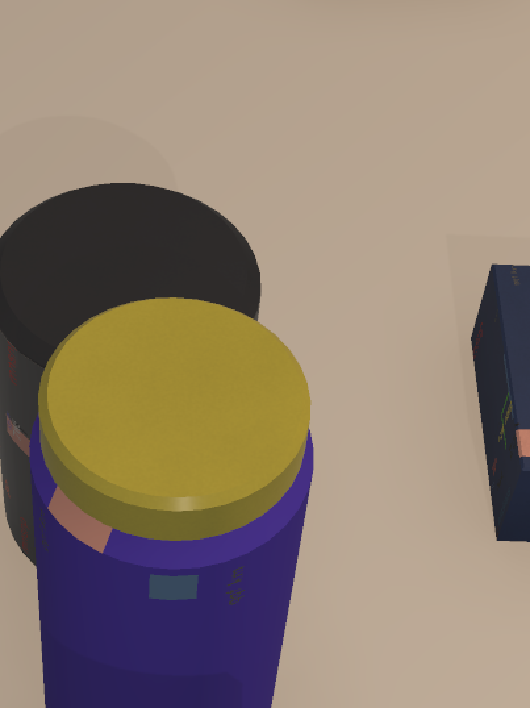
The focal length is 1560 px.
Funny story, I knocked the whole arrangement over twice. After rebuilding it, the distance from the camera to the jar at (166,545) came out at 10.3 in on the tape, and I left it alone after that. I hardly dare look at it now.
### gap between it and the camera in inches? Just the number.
10.3

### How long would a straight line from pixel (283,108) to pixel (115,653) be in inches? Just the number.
10

